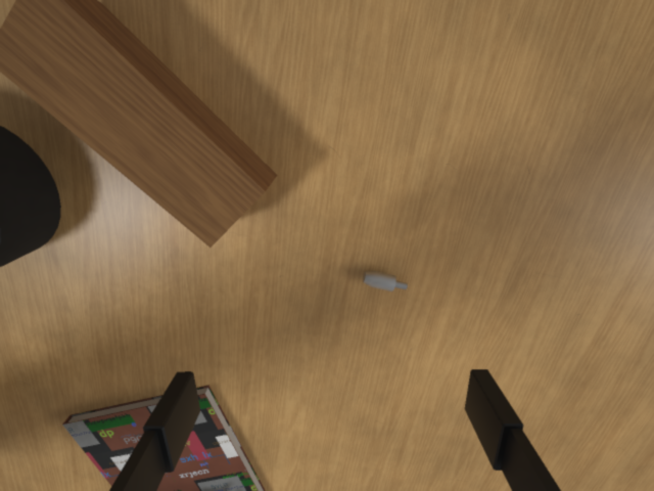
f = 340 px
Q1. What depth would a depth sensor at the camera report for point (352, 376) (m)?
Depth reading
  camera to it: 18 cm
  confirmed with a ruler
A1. 0.18

